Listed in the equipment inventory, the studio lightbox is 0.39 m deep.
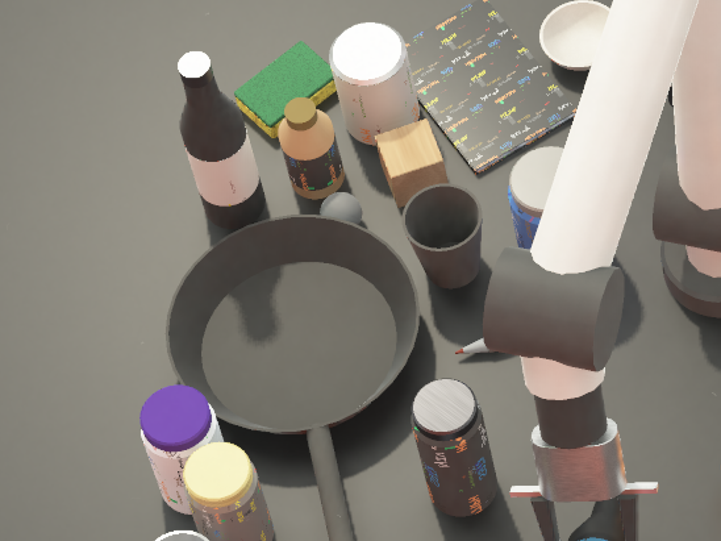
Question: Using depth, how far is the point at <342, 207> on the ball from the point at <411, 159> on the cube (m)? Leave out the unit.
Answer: 0.08

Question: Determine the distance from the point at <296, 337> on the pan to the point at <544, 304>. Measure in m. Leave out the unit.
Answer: 0.52

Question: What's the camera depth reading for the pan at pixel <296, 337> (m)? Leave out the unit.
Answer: 4.17

